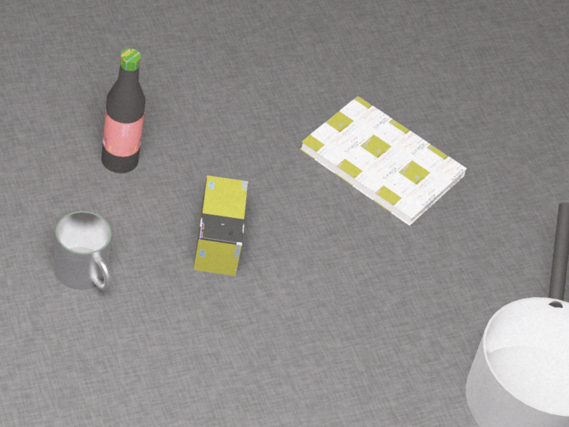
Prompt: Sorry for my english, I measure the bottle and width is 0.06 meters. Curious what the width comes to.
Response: 0.06 meters.

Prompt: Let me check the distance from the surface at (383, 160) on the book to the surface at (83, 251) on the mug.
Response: 0.55 meters.

